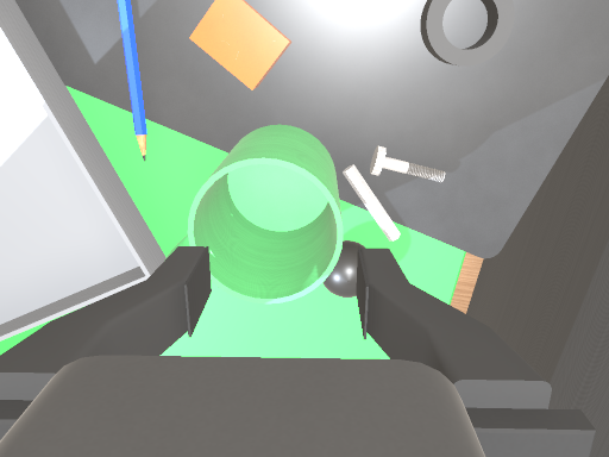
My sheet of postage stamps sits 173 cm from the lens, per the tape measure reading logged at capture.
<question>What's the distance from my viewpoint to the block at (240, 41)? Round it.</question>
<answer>29 cm, roughly.</answer>
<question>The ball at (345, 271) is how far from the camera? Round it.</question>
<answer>The camera is 33 cm from the ball at (345, 271).</answer>
